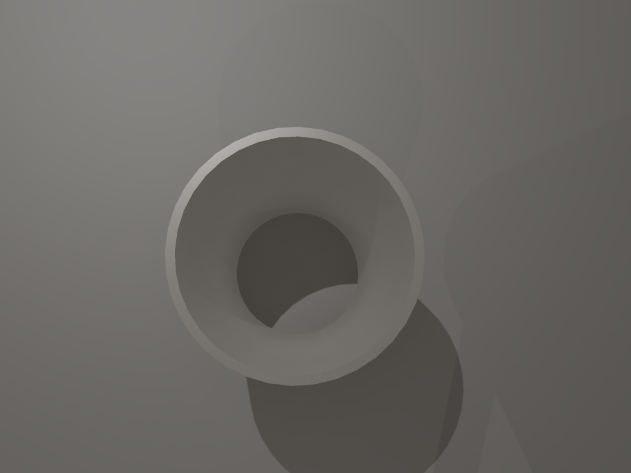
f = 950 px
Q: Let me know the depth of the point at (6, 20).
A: 398 mm
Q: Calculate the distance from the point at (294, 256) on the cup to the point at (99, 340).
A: 86 mm
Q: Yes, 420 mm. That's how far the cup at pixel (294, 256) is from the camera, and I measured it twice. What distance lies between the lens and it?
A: 420 mm
